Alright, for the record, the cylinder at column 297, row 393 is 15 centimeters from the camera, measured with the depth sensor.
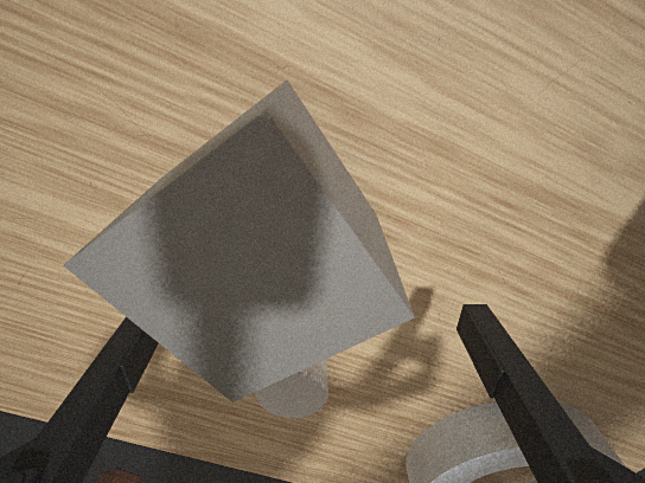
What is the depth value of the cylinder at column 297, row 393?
15 centimeters
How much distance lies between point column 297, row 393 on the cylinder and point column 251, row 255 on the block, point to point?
10 centimeters
